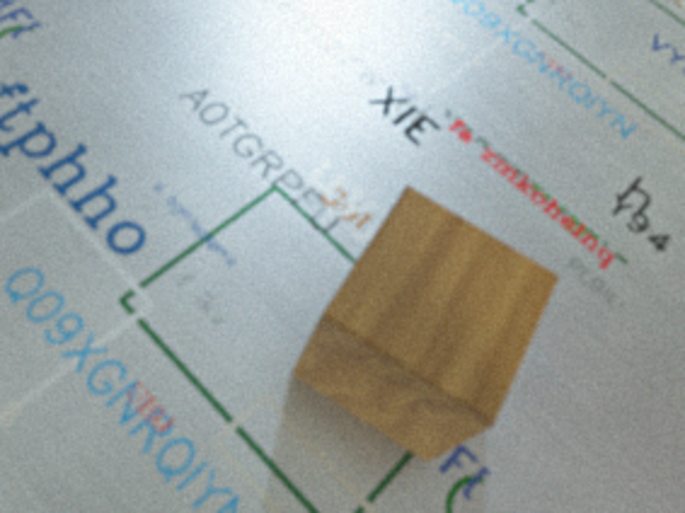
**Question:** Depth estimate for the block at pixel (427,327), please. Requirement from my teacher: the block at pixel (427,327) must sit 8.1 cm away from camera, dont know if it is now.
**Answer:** 12.4 cm

